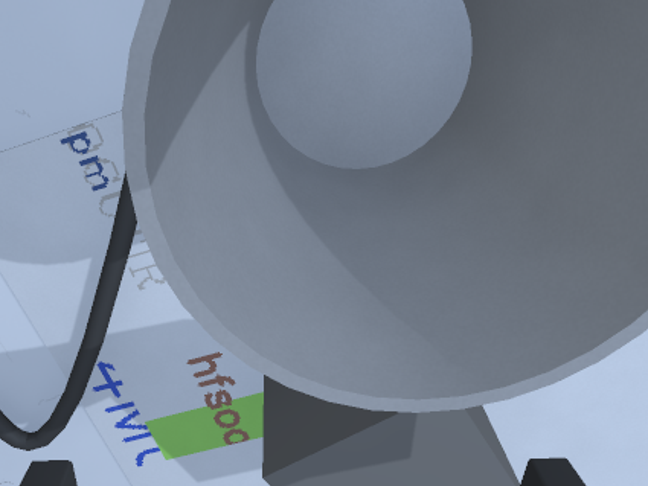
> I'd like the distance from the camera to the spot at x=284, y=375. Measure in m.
0.098m
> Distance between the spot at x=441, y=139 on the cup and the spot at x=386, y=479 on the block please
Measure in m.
0.096m
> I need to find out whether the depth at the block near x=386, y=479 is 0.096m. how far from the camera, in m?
0.158m
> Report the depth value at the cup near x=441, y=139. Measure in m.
0.169m
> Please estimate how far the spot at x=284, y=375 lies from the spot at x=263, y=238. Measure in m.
0.034m
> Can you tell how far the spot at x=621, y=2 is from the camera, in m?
0.105m
